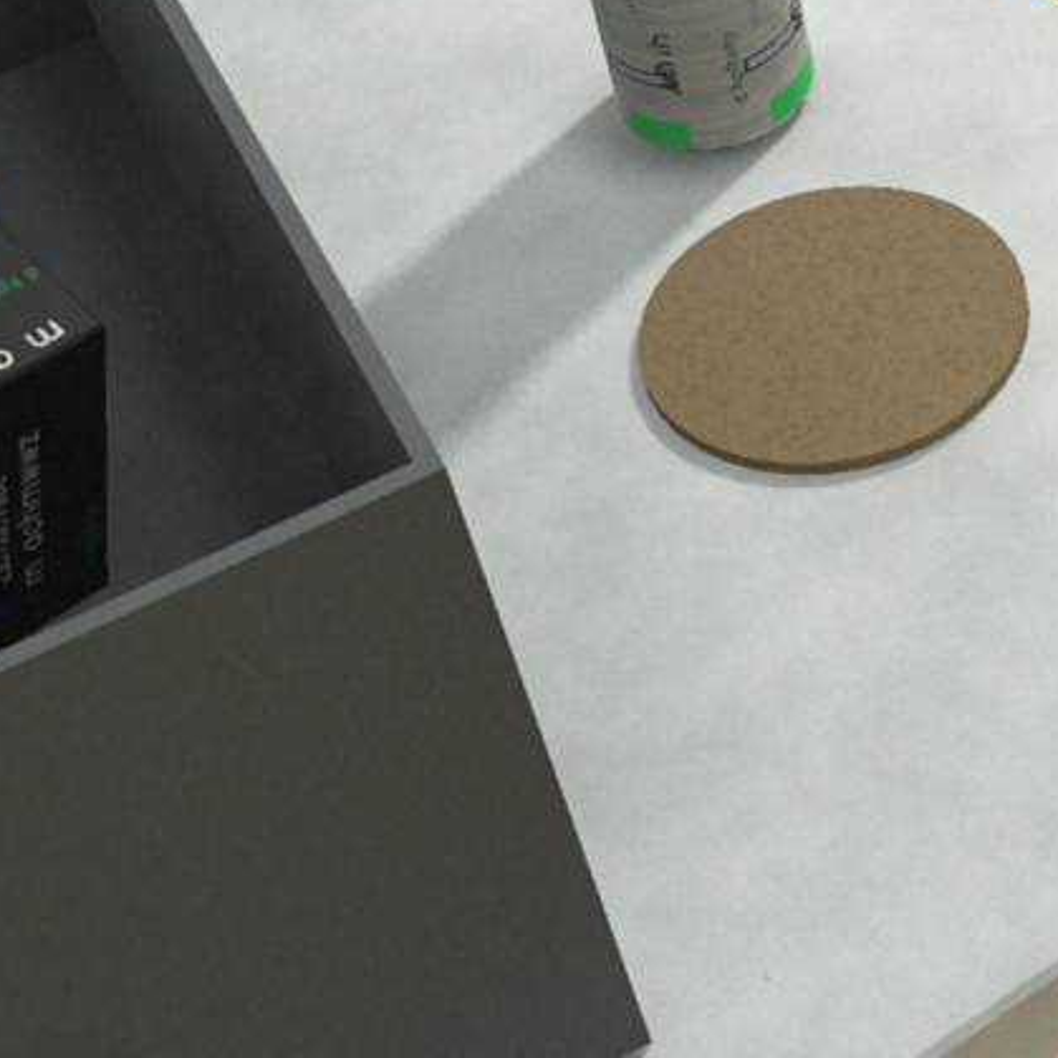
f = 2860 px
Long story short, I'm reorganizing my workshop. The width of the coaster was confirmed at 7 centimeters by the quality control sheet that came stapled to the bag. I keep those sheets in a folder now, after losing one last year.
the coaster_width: 7 centimeters
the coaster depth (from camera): 51 centimeters
